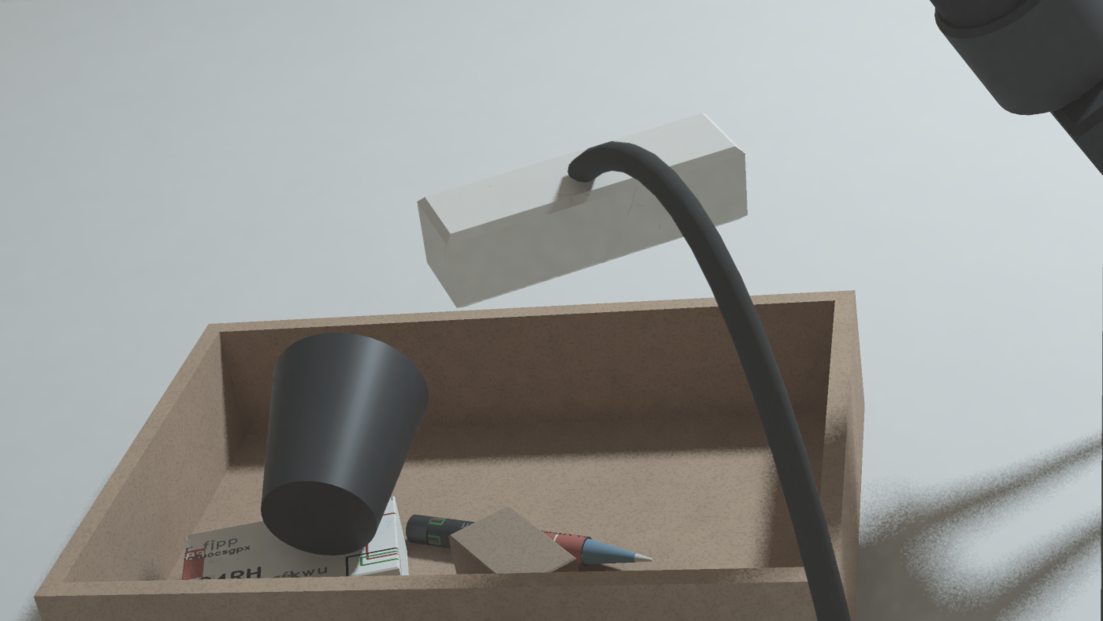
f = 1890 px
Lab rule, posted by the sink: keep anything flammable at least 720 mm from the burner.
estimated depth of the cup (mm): 929
